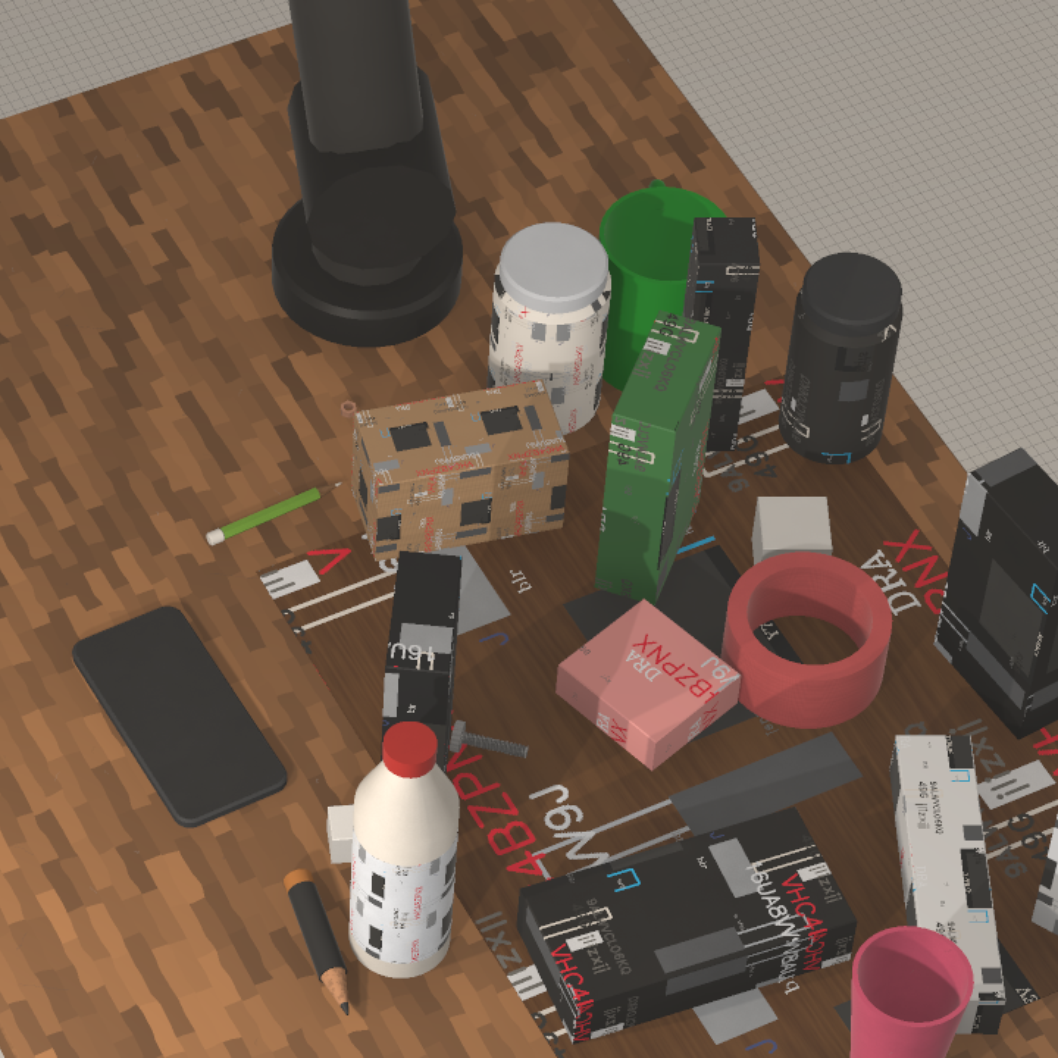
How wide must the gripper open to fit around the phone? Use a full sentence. The physical width of the phone comes out to 0.07 m.
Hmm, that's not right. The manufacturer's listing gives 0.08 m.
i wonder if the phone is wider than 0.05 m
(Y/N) Y.
